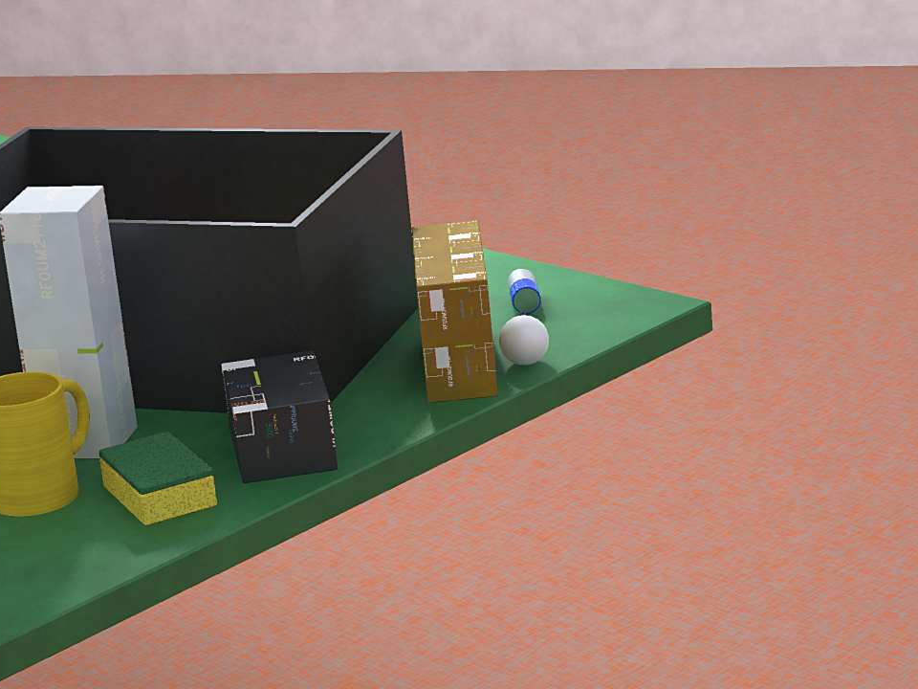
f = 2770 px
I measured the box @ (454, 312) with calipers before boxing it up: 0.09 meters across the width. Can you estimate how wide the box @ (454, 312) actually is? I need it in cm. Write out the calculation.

True size = 9.0 cm, as given
No estimate is needed, so the answer is 9.0 cm.
